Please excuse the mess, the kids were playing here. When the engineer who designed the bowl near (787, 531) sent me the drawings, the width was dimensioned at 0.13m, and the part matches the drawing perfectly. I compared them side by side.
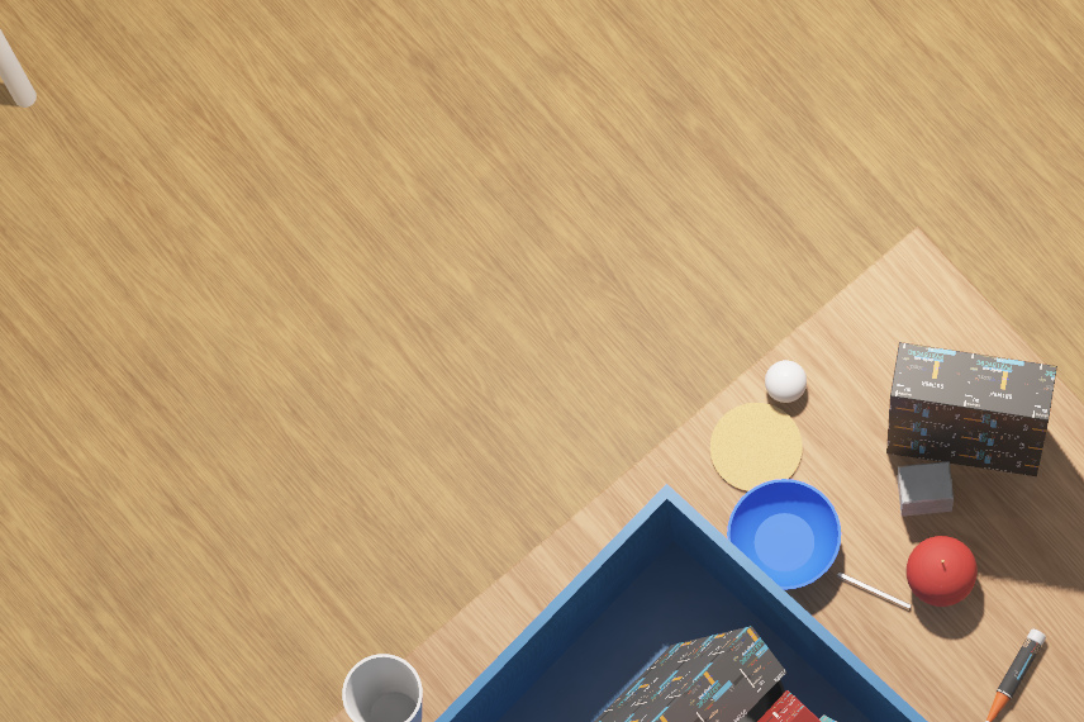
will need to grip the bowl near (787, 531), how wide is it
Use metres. 0.13
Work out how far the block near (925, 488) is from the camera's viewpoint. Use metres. 4.5
